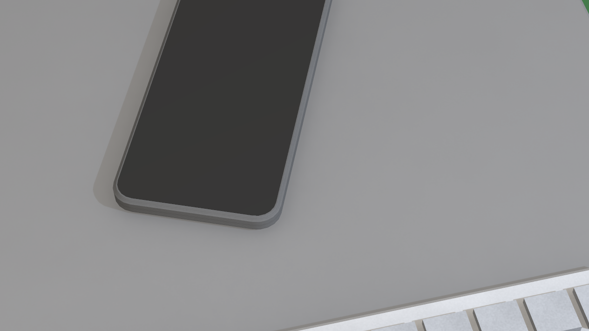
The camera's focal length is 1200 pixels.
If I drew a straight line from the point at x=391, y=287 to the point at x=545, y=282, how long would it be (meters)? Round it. 0.06 metres
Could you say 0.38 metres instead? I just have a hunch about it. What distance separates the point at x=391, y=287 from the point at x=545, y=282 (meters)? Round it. 0.06 metres
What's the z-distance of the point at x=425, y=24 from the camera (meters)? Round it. 0.54 metres
